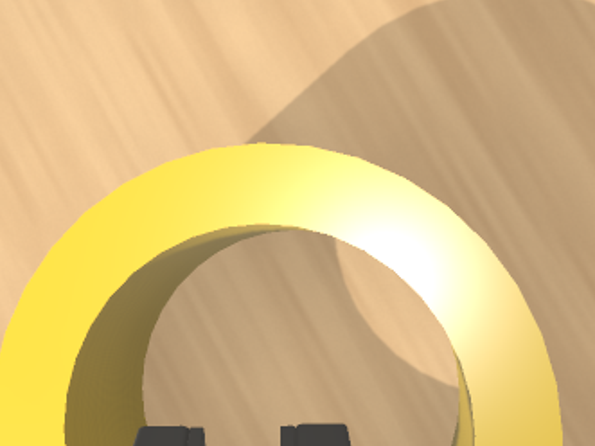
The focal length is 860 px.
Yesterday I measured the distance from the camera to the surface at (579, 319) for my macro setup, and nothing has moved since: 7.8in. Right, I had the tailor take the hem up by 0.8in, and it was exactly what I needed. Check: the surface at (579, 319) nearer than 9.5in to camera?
Yes
